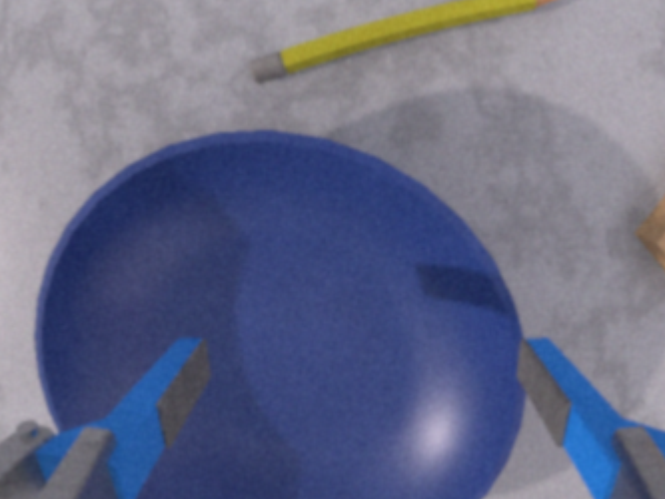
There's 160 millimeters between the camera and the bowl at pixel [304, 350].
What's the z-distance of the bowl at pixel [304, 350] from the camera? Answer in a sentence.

Seen from the camera, the bowl at pixel [304, 350] lies at a depth of 160 millimeters.

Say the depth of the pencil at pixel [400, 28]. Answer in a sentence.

Relative to the camera, the pencil at pixel [400, 28] sits at a depth of 132 millimeters.

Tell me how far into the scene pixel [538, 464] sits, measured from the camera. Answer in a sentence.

Pixel [538, 464] has a depth from the camera of 169 millimeters.

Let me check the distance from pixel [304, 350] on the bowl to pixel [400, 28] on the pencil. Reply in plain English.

Straight-line distance, pixel [304, 350] on the bowl to pixel [400, 28] on the pencil: 104 millimeters.

